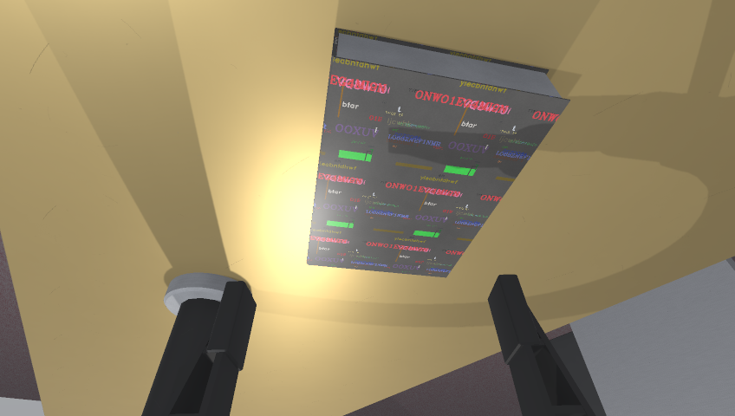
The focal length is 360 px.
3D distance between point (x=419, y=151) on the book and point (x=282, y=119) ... 3.6 inches.
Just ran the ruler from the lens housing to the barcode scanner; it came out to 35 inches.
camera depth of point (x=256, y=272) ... 14.7 inches.
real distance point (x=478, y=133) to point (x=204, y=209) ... 8.9 inches.
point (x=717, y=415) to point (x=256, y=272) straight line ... 72.8 inches.
